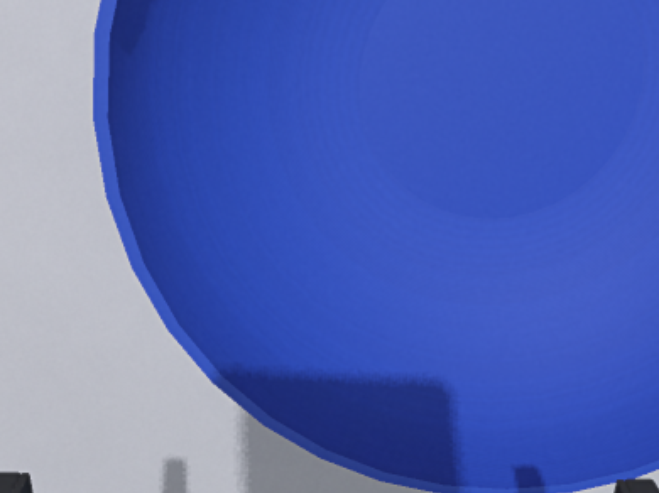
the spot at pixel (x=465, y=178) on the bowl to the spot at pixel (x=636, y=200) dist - 5 cm.
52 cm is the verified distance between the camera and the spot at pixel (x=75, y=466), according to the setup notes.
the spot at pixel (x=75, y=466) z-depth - 52 cm.
